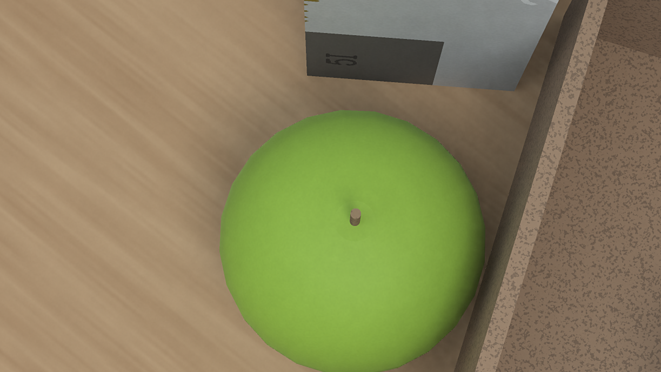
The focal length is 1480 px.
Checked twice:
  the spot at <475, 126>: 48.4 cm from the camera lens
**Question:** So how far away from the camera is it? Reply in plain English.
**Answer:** I'll go with the given 48.4 cm.

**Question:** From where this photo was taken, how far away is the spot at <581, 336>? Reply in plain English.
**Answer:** 46.7 cm from the camera.

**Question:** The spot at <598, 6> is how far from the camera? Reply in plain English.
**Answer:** 40.3 cm.

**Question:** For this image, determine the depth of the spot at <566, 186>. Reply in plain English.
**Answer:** 47.7 cm from the camera.

